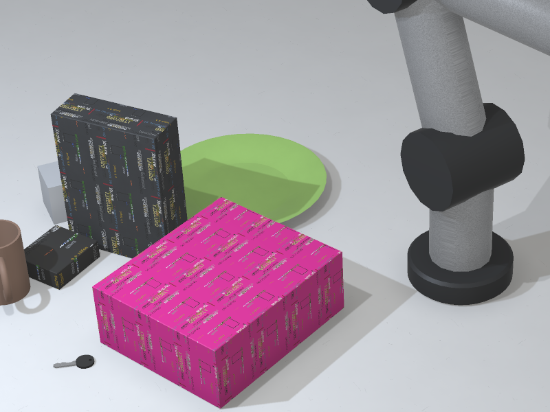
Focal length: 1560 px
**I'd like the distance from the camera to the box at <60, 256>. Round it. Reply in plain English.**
I'd say 2.1 meters.

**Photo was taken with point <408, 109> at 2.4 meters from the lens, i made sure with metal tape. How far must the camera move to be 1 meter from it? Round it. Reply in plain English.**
It works out to 1.4 meters.

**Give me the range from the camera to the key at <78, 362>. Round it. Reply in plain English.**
1.9 meters.

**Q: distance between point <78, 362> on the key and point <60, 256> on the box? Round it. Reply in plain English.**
0.2 meters

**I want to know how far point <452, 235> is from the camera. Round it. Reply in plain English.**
Depth: 2 meters.

